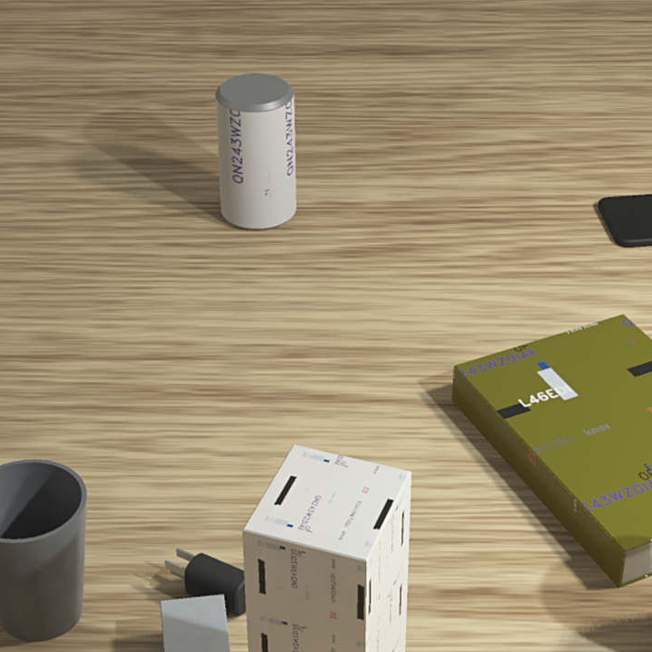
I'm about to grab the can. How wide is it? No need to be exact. 0.06 meters
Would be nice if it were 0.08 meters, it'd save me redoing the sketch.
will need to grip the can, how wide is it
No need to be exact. 0.06 meters
